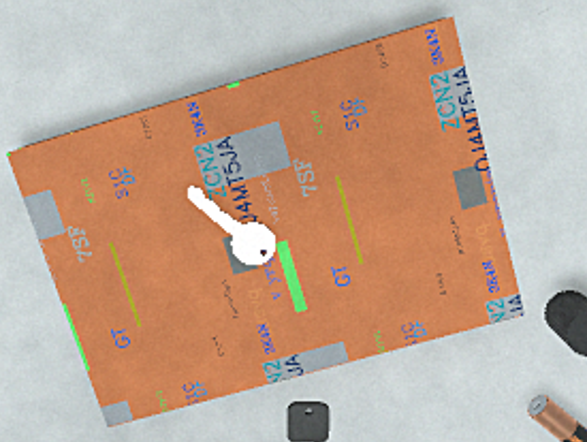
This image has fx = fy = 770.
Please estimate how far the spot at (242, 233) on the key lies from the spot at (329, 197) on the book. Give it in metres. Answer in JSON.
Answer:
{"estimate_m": 0.046}
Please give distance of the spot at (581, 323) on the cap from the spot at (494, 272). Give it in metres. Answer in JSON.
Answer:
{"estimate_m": 0.048}
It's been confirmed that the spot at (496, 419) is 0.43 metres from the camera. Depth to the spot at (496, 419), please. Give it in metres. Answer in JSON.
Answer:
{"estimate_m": 0.43}
